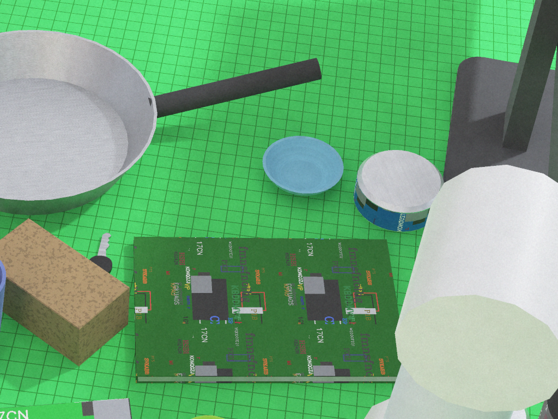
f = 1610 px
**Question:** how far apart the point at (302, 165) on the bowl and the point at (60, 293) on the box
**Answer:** around 31.7 centimetres

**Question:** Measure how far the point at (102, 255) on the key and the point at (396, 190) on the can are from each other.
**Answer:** around 28.8 centimetres

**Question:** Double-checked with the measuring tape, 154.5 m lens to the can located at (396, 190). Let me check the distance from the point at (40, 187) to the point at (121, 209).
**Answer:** around 8.1 centimetres

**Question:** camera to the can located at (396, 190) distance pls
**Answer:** About 154.5 centimetres, going by the photo. Is 154.5 m a typo?

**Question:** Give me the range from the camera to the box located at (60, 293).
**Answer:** around 139.4 centimetres

